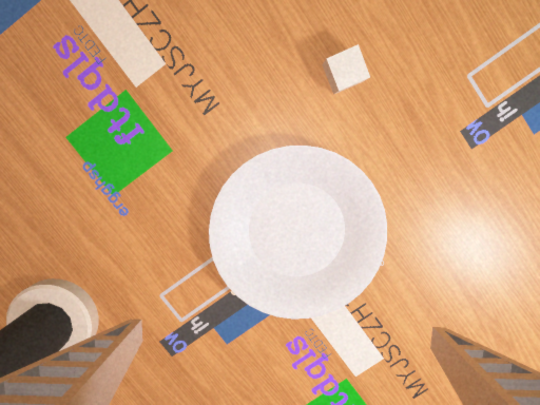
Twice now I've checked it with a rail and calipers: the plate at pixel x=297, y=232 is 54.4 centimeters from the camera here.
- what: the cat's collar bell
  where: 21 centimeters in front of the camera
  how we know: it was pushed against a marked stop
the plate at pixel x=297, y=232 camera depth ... 54.4 centimeters
